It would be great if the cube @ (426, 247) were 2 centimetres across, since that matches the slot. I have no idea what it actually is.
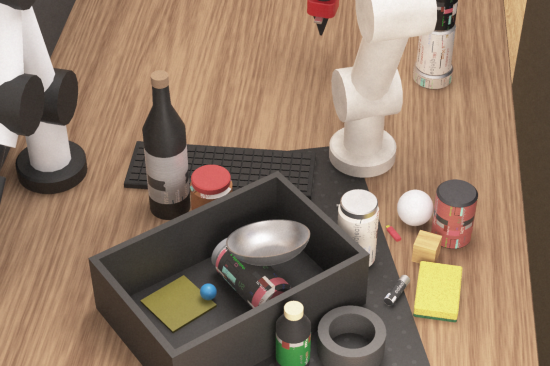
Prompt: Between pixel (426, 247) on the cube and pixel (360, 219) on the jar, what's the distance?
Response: 15 centimetres

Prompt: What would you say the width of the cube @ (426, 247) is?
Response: 5 centimetres

